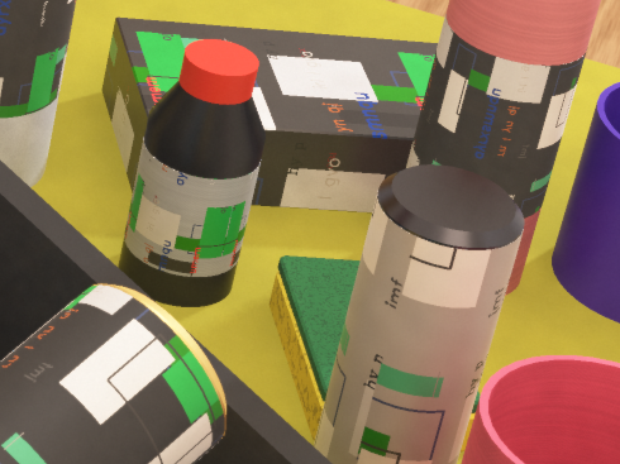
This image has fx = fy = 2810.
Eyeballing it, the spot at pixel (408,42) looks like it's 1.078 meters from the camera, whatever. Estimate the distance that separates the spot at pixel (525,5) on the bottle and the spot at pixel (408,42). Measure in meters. 0.184 meters
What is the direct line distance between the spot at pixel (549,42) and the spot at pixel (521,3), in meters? 0.021 meters
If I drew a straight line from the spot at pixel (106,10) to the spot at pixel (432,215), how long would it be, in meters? 0.419 meters
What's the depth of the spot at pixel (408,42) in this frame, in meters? 1.309 meters
